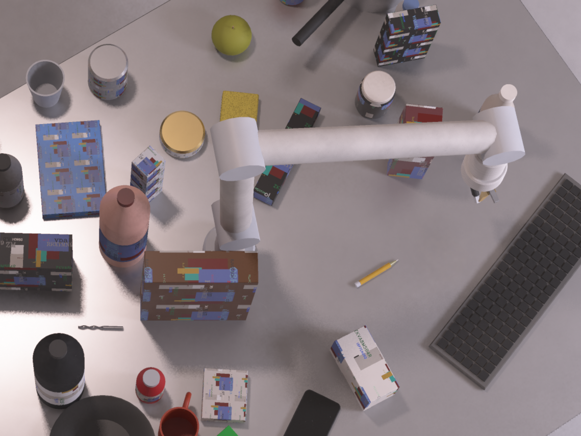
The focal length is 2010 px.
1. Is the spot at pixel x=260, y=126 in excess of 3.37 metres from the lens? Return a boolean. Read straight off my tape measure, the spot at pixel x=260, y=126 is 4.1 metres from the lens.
True.
